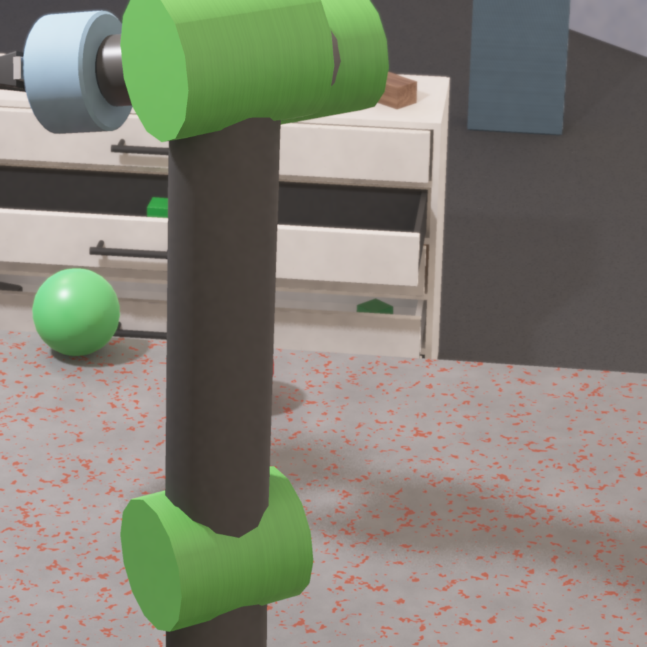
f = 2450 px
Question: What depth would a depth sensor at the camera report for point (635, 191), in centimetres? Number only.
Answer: 436

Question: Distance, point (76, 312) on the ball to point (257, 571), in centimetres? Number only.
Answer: 61

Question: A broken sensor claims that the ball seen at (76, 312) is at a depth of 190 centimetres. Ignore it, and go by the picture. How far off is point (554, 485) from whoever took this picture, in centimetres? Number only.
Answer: 190

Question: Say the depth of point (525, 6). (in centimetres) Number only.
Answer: 452

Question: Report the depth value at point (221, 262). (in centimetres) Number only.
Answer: 139

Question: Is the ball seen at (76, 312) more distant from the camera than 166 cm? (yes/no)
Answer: Yes

